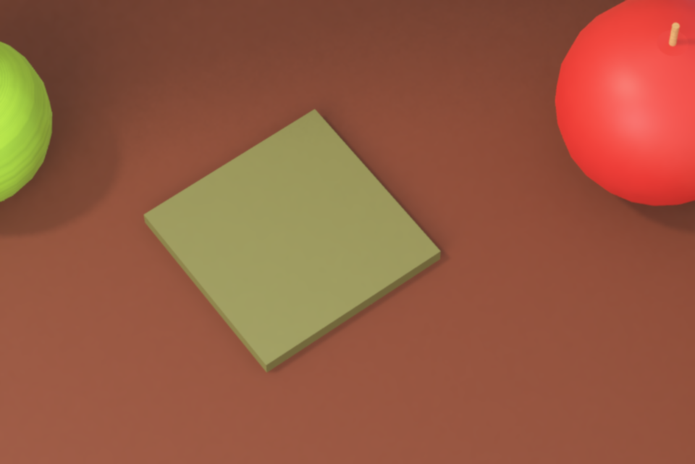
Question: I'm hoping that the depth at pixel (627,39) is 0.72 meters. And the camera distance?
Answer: 0.794 meters

